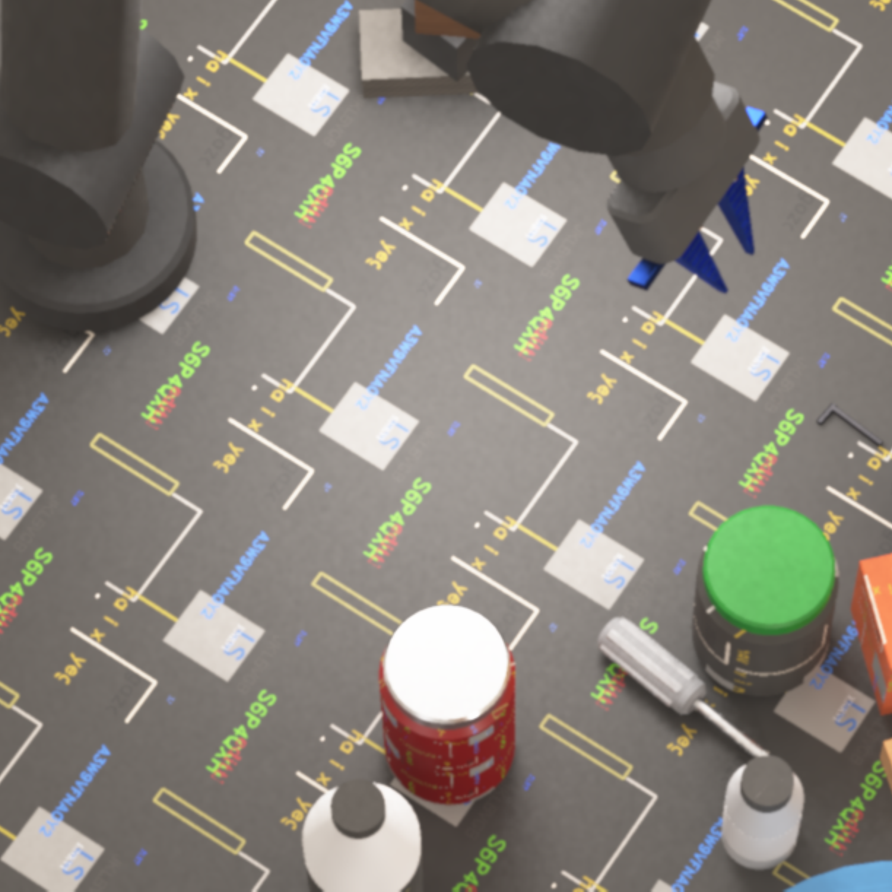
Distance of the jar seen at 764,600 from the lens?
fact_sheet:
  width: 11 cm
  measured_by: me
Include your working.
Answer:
Actual size = 11.0 cm, as given
Edges: (695, 589), (832, 612)
Size in pixels = sqrt((832 - 695)^2 + (612 - 589)^2) = 139 px
Focal length: about 4500 px
Distance = focal length * actual size / size in pixels = 4500 * 11.0 / 139 = 356.1 cm
